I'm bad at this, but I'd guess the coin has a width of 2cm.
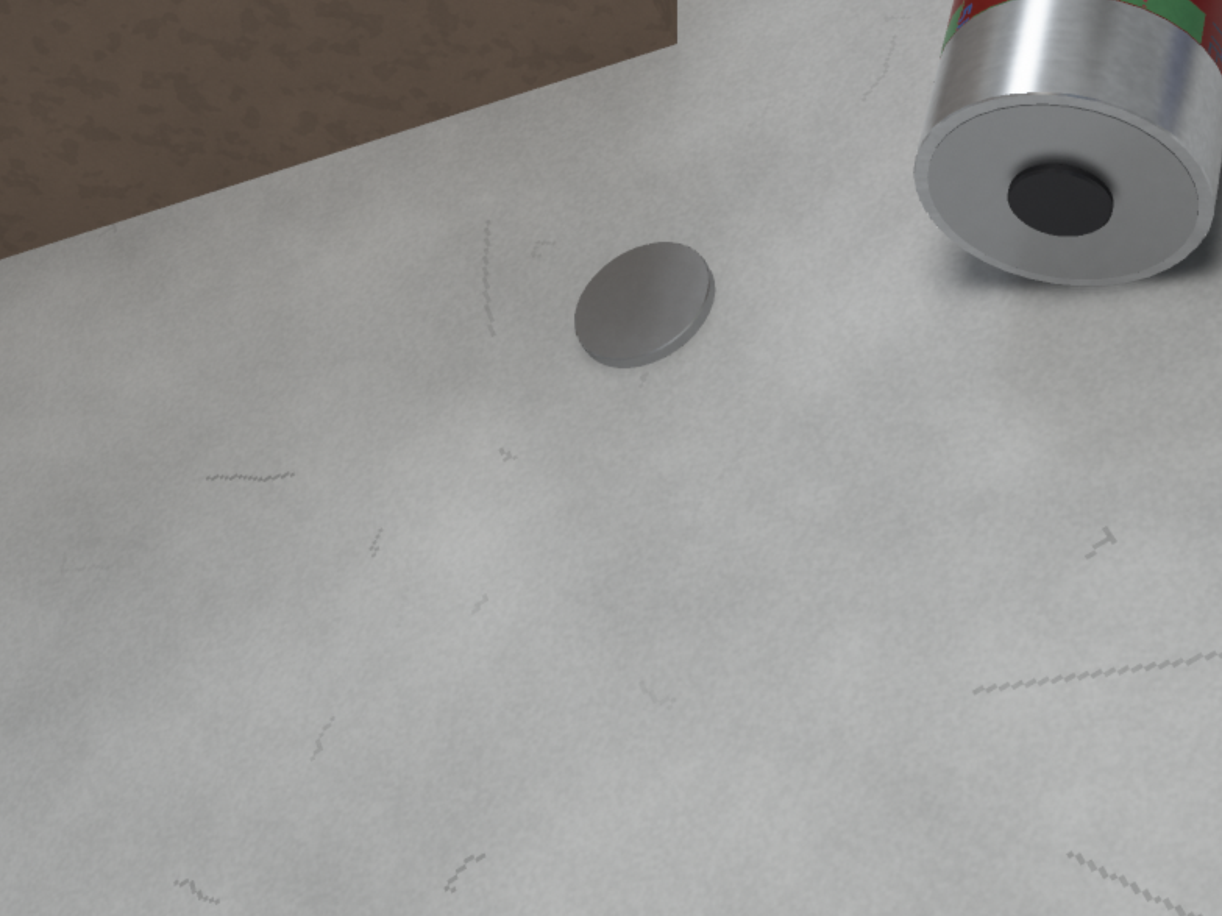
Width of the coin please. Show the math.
Distance from the camera ≈ 29.6 cm
Opposite edges: (586, 348), (703, 260)
Apparent span = √((703 − 586)² + (348 − 260)²) = 146 px
Focal length ≈ 2360 px
Real span = distance from the camera × apparent span ÷ focal length = 29.6 × 146 ÷ 2360 = 1.8 cm
